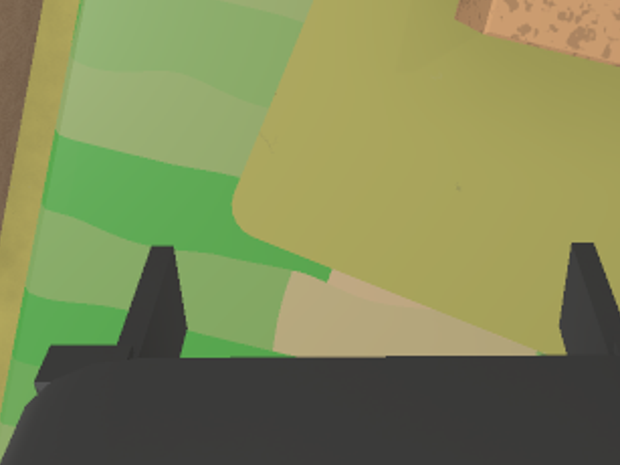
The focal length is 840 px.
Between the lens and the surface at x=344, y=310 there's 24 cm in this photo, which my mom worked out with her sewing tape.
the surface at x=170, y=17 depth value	21.6 cm
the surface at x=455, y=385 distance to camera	11.6 cm
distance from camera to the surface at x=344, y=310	24 cm
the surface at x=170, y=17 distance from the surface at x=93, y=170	4.6 cm
